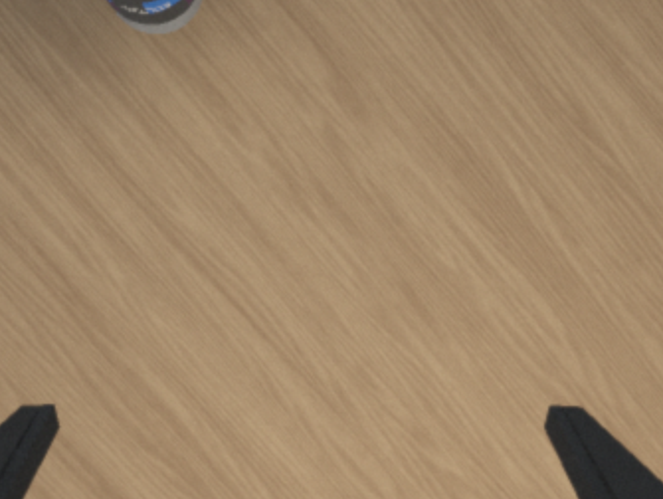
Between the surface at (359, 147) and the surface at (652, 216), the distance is 6.4 inches.
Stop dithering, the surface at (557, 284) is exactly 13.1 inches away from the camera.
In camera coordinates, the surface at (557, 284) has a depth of 13.1 inches.
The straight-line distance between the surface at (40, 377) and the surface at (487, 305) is 9.3 inches.
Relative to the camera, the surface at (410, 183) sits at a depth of 12.7 inches.
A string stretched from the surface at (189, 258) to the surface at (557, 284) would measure 7.7 inches.
